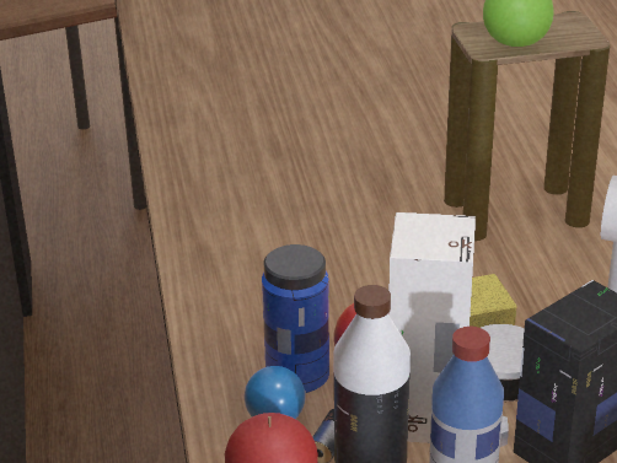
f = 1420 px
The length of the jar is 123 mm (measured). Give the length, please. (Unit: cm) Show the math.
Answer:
Physical span = 12.3 cm, as given
No estimate is needed, so the answer is 12.3 cm.
